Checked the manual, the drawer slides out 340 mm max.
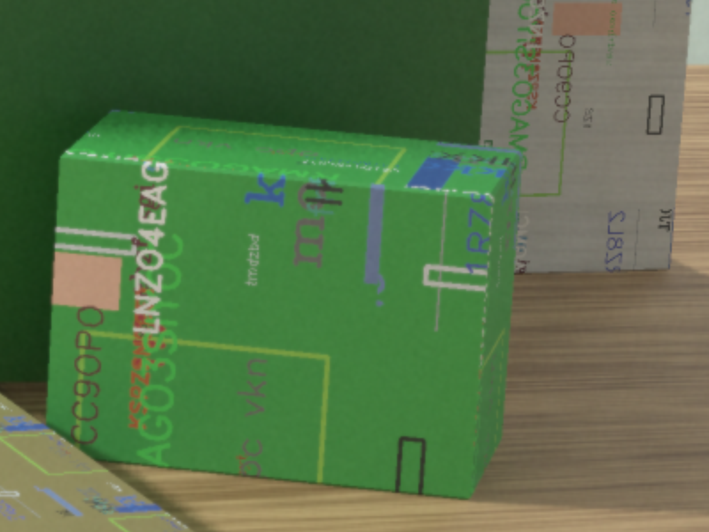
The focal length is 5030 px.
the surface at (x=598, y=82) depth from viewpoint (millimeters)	1317
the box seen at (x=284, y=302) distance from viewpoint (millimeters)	1105
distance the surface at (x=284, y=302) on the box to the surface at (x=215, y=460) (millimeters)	40
